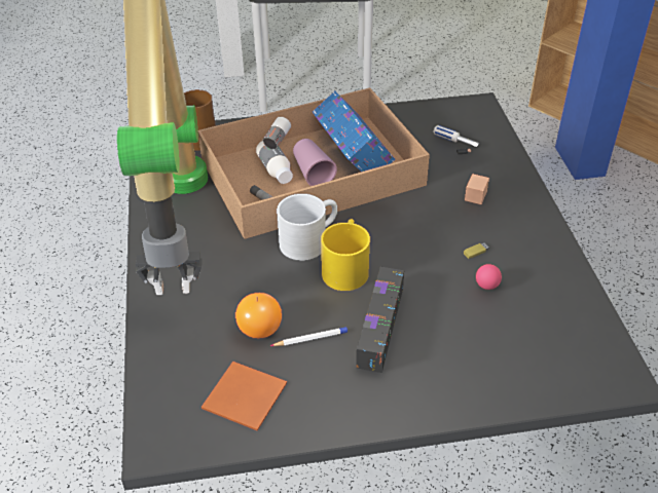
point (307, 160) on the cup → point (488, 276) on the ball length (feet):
1.4
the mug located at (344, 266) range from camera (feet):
4.5
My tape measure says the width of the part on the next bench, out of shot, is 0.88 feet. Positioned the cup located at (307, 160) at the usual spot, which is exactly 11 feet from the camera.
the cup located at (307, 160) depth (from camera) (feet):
11
